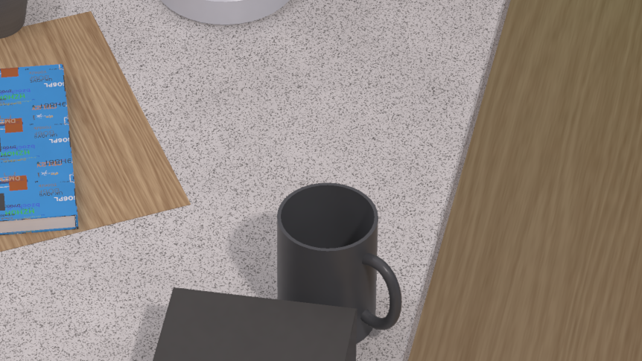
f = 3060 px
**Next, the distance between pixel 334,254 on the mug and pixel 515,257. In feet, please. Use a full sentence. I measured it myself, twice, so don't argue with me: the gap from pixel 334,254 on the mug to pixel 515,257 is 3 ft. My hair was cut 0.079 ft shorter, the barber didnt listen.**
The segment joining pixel 334,254 on the mug and pixel 515,257 has a length of 3 ft.

